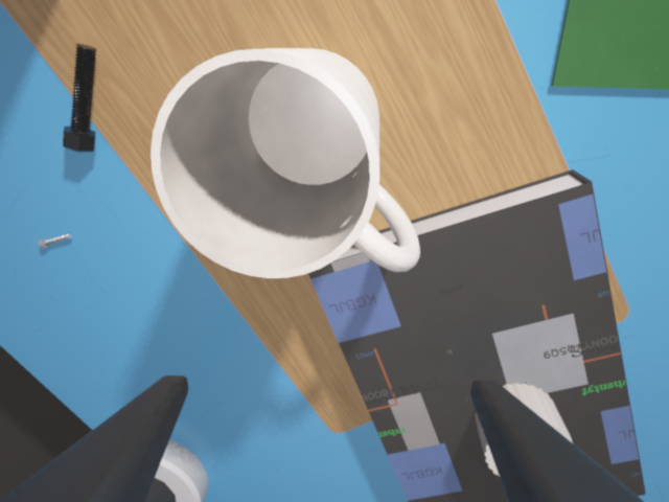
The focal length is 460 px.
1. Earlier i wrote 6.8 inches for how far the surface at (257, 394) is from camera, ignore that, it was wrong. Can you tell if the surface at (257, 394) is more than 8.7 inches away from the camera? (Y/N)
Y
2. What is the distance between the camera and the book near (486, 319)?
10.3 inches
